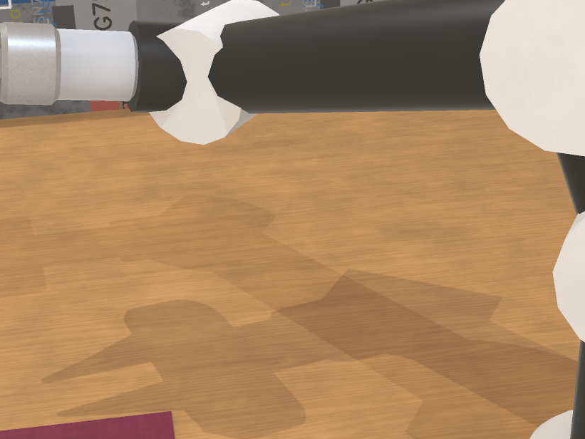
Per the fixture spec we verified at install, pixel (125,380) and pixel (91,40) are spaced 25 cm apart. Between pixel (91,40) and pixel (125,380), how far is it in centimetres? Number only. 25
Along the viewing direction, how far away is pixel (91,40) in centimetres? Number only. 79.5
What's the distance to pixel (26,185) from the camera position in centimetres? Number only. 111.9
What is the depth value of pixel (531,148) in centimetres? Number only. 118.5
